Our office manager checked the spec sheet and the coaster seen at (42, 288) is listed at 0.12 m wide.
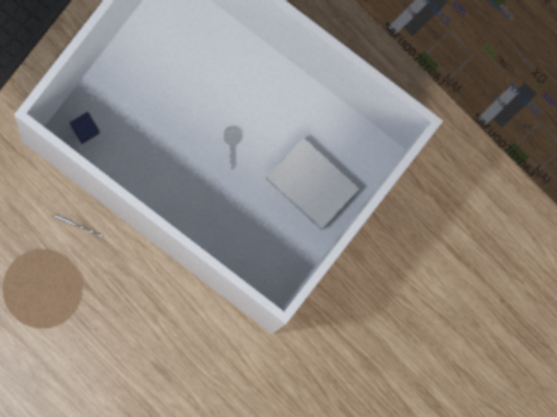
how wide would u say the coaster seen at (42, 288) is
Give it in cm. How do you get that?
Physical size = 12.0 cm (your figure)
So the width is 12.0 cm.
